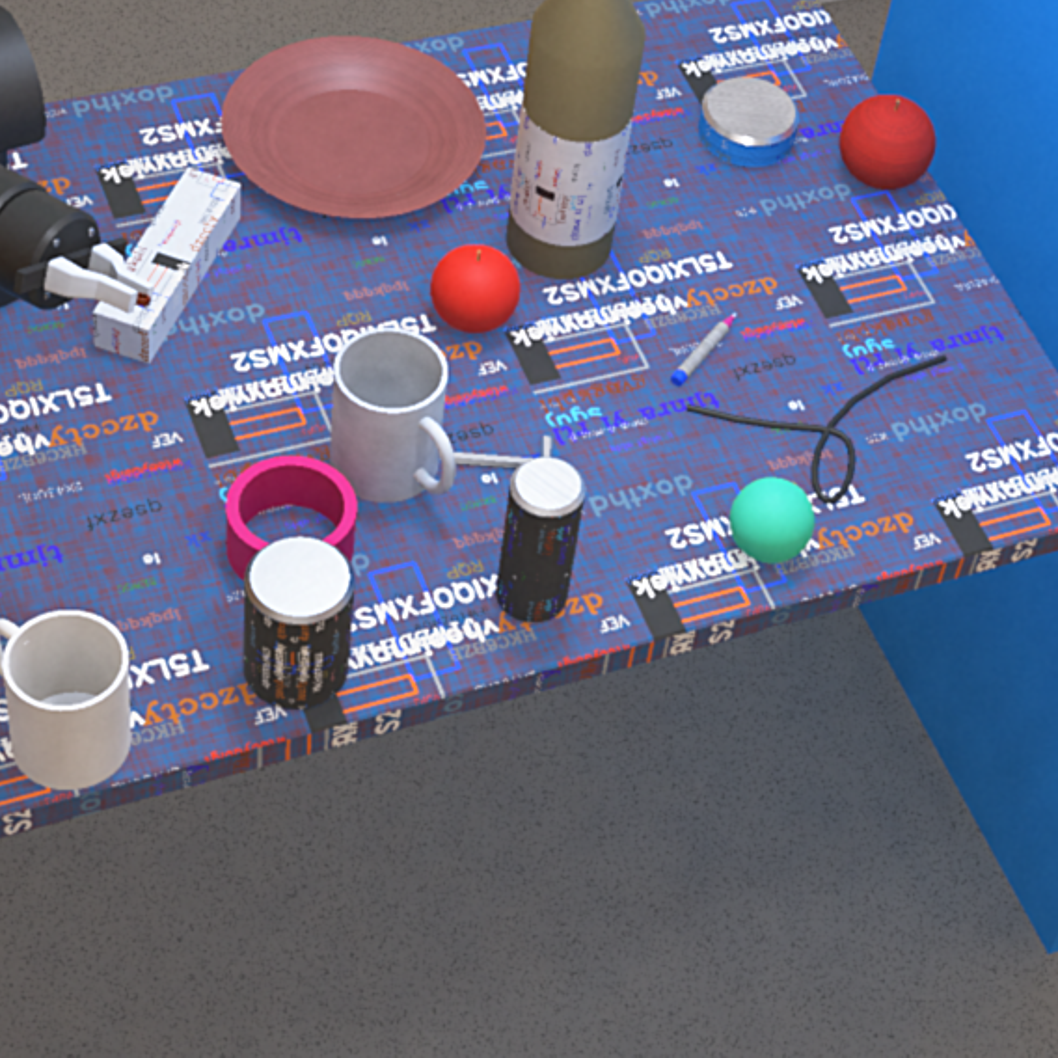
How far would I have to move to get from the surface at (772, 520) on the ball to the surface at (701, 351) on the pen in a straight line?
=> 0.21 m
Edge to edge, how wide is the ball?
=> 0.06 m
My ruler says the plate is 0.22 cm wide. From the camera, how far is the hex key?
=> 2.02 m
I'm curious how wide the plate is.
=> Roughly 0.22 m. The 0.22 cm figure must have the wrong number or unit.
